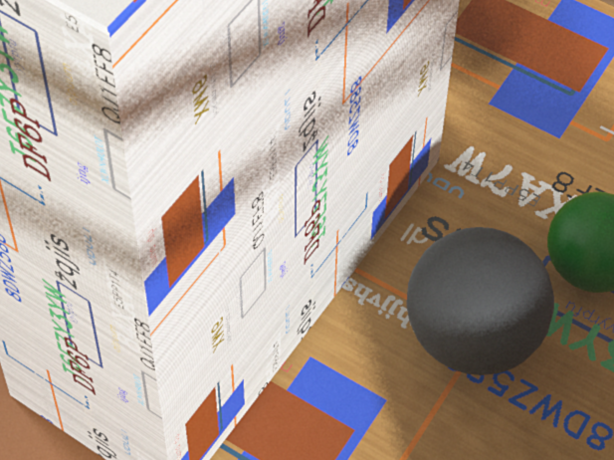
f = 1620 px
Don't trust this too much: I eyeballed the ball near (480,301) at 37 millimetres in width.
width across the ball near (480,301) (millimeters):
41
